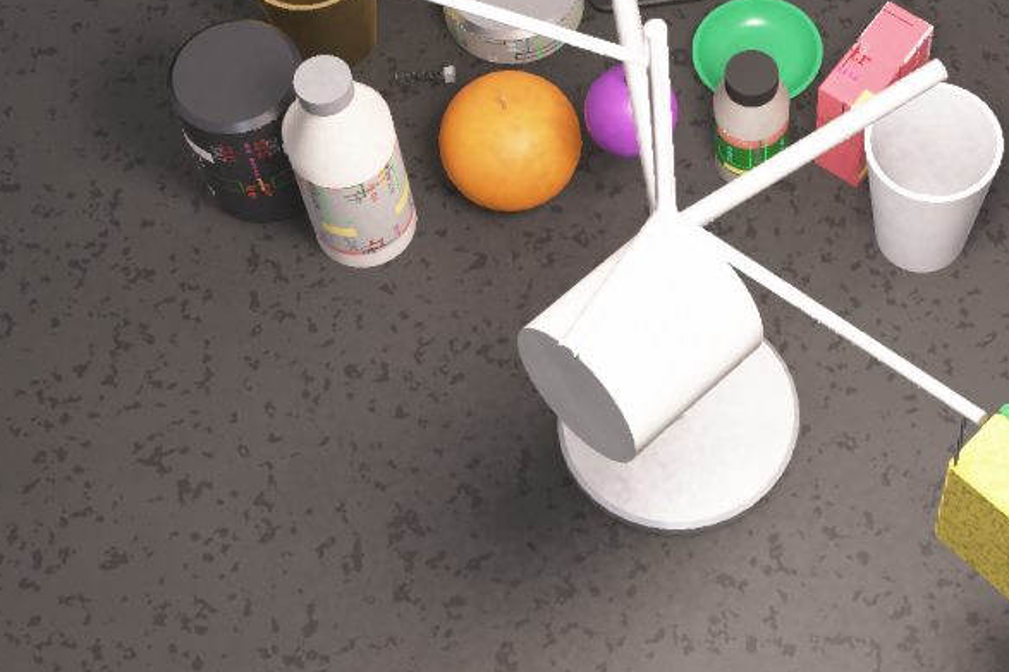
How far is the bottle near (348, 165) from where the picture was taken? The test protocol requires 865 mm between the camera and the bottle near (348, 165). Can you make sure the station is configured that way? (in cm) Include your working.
Actual size ≈ 5.8 cm
Edges: (295, 177), (398, 143)
Apparent size = √((398 − 295)² + (177 − 143)²) = 108 px
Focal length ≈ 2250 px
Distance from the camera = focal length × actual size ÷ apparent size = 2250 × 5.8 ÷ 108 = 120.8 cm
